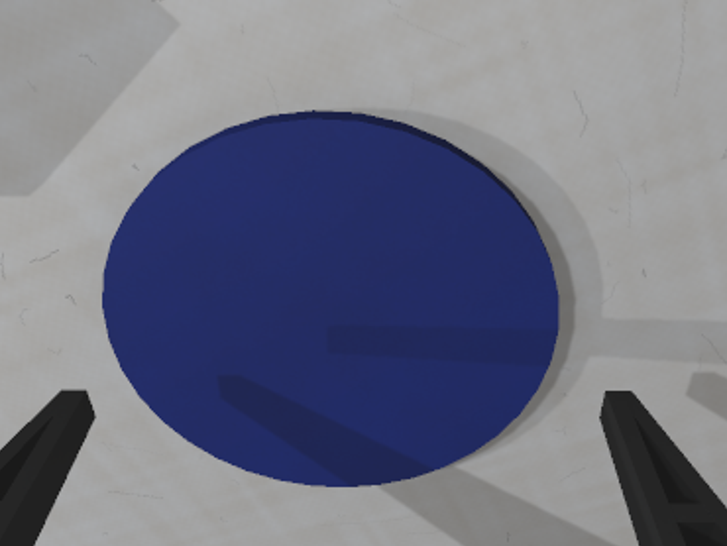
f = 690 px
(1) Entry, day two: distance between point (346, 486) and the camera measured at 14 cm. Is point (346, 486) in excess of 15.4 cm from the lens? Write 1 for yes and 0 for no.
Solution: 0
